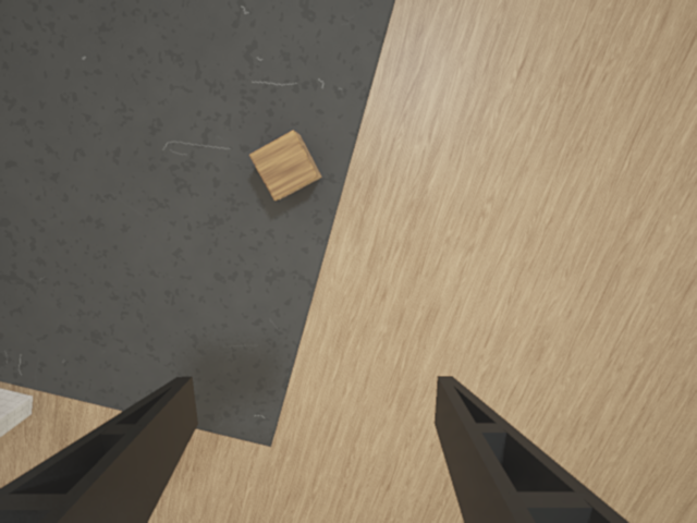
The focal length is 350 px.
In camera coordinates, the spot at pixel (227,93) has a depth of 230 millimeters.
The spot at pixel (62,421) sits 1165 millimeters from the camera.
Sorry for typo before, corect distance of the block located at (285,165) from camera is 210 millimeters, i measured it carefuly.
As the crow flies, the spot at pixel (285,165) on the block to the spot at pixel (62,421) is 1431 millimeters.
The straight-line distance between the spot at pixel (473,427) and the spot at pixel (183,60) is 257 millimeters.
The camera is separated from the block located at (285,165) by 210 millimeters.
